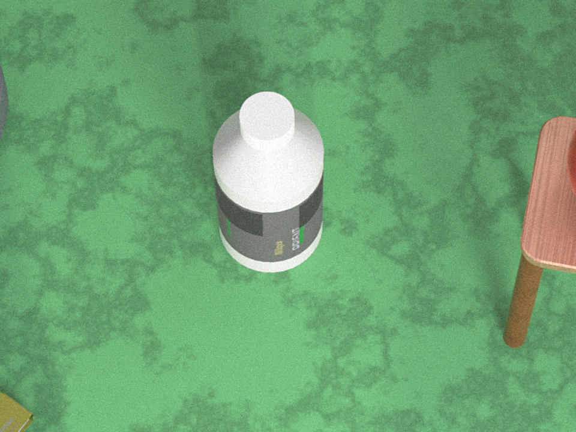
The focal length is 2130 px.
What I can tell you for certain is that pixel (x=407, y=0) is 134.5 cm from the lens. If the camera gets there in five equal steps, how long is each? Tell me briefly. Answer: It works out to 26.9 cm.
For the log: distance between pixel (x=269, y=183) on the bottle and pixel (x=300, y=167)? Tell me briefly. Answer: I get 2 cm.
